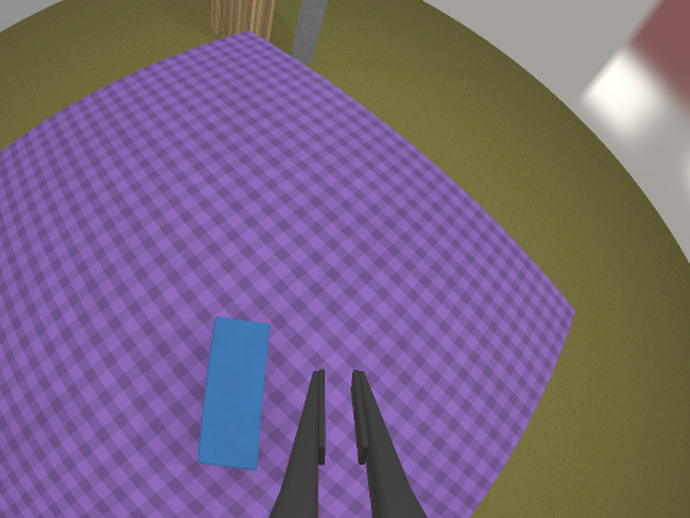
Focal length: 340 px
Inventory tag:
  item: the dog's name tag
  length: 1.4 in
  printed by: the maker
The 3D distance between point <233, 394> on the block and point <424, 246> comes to 10 in.
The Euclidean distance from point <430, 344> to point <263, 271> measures 7 in.
